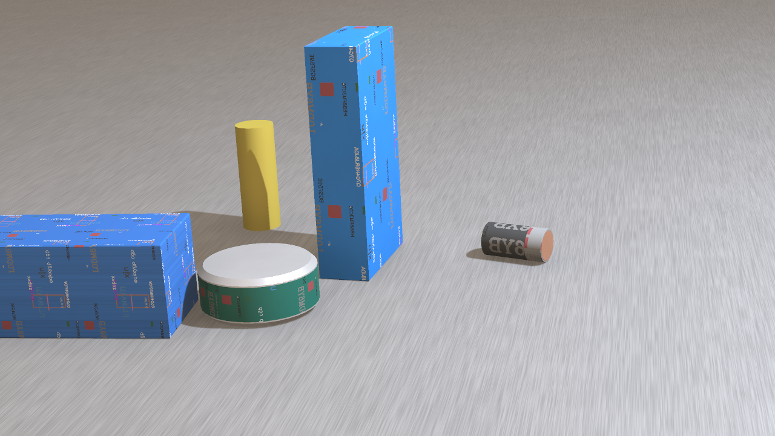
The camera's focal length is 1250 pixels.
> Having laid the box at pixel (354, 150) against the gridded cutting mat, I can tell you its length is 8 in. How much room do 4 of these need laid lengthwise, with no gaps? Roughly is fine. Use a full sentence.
That comes to 32 in.
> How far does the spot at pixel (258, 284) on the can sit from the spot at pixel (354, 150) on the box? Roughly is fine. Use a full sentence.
As the crow flies, the spot at pixel (354, 150) on the box to the spot at pixel (258, 284) on the can is 5 in.
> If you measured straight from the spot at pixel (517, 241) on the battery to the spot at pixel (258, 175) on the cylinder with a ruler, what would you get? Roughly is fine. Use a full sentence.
The vector from the spot at pixel (517, 241) on the battery to the spot at pixel (258, 175) on the cylinder has a length of 10 in.
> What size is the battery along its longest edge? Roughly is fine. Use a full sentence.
Along its longest axis, the battery measures 2 in.
